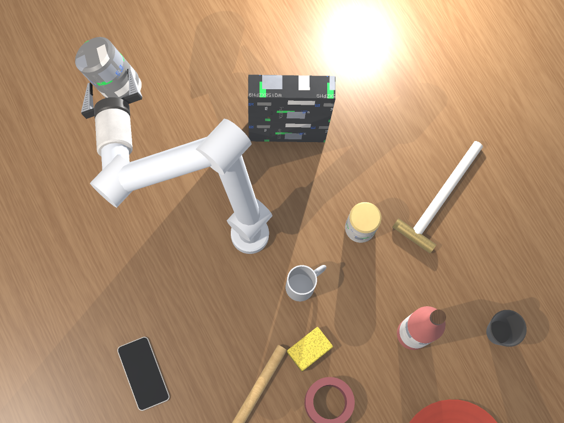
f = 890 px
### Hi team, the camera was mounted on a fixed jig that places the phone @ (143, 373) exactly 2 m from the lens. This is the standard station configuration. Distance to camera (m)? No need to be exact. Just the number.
2

